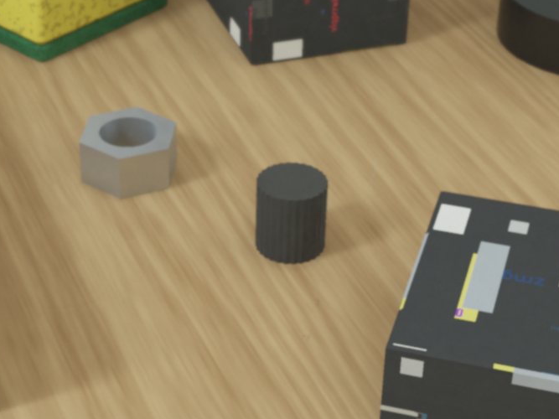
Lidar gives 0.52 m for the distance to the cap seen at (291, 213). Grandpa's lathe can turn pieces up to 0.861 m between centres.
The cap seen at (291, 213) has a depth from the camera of 0.52 m.
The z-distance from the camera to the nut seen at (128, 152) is 0.558 m.
